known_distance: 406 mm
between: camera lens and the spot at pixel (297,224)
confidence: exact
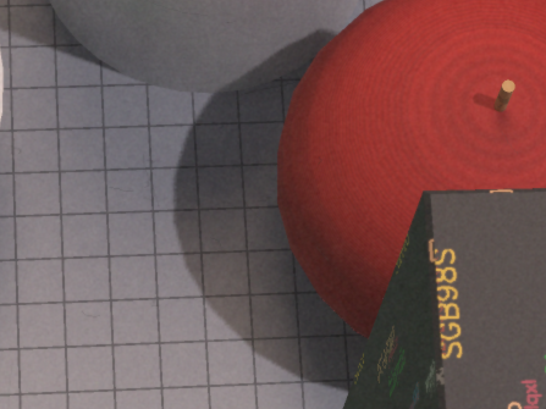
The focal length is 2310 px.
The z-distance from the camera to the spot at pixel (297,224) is 406 mm.
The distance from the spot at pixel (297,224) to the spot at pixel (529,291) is 159 mm.
